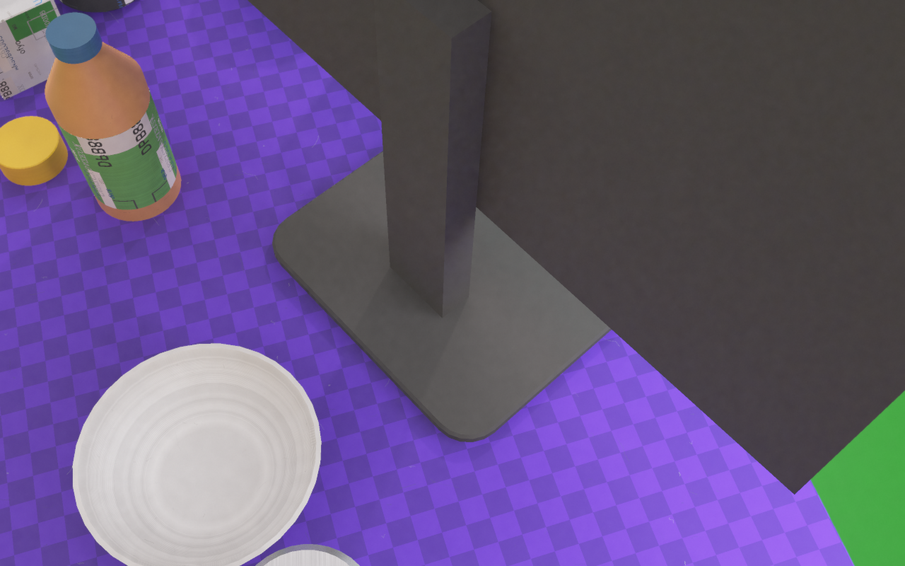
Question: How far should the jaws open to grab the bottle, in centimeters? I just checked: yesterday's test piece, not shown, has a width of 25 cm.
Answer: Roughly 6.2 cm

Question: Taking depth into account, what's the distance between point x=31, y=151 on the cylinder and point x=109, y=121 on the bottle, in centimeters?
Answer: Roughly 13.3 cm

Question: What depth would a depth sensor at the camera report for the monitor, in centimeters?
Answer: Roughly 45.8 cm

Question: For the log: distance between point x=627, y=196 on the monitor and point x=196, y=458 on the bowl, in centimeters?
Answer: Roughly 33.5 cm

